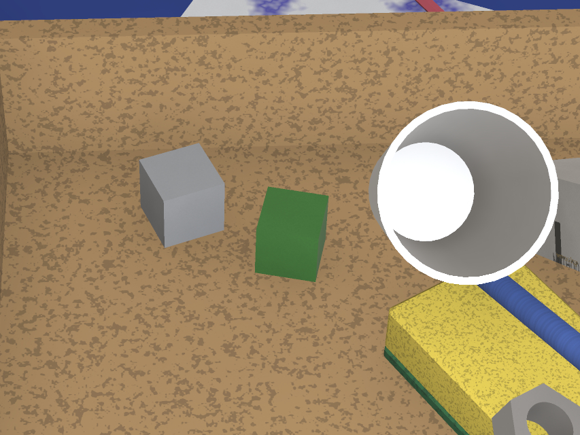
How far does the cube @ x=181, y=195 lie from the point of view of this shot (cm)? 76.9 cm
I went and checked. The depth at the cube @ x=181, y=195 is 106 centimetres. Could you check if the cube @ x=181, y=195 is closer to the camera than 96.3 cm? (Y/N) N
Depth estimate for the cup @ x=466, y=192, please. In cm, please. 104.6 cm
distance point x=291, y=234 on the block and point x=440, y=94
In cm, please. 16.9 cm
